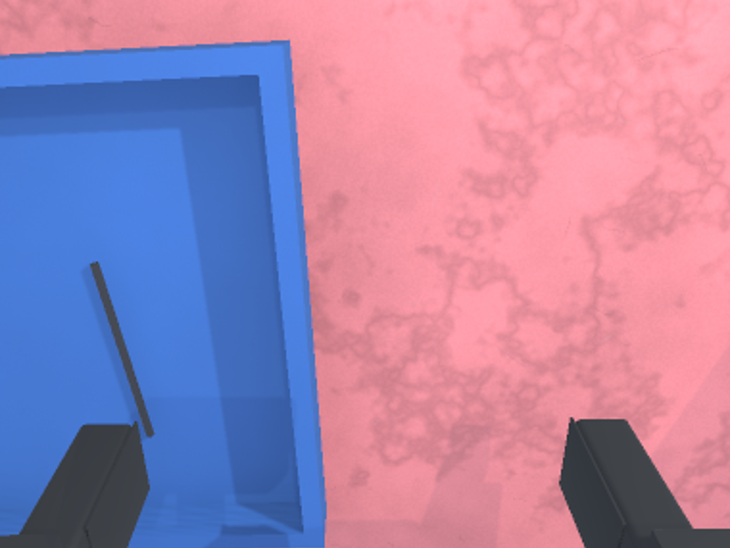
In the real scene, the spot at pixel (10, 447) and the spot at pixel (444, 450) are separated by 155mm, point to point.
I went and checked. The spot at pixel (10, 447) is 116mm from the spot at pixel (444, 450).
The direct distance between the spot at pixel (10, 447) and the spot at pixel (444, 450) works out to 116mm.
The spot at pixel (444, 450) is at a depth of 178mm.
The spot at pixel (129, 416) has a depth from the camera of 171mm.
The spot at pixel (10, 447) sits 175mm from the camera.
